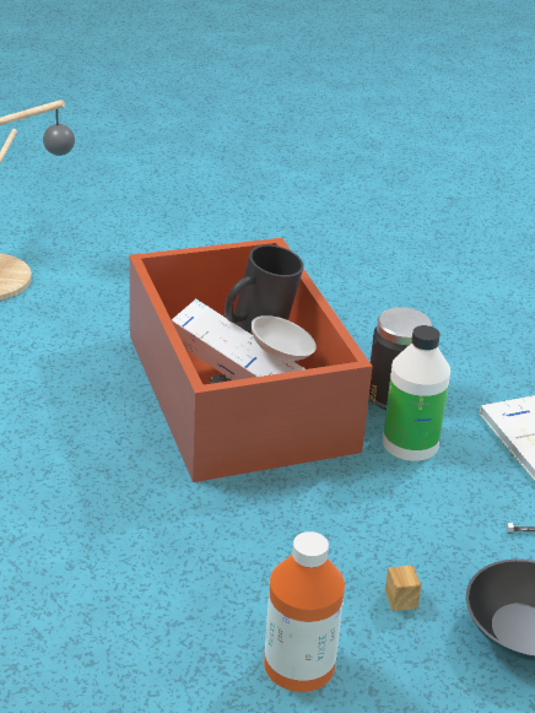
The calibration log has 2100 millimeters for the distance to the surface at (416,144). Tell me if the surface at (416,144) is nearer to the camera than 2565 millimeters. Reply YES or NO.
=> YES
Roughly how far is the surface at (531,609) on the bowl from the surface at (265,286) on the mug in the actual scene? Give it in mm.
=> approx. 463 millimeters
